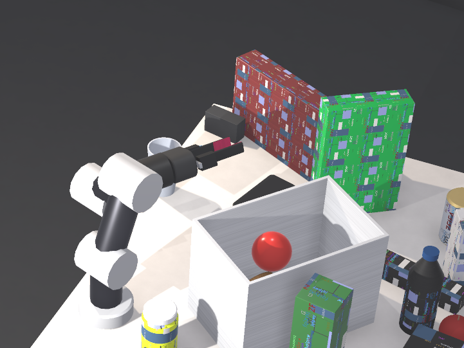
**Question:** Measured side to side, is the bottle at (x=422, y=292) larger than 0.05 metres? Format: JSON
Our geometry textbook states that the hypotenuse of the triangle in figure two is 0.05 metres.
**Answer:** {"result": true}

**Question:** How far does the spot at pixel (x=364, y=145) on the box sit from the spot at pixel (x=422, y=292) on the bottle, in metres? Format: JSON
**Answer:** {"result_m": 0.38}

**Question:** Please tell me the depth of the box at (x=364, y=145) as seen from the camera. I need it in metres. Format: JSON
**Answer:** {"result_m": 2.72}

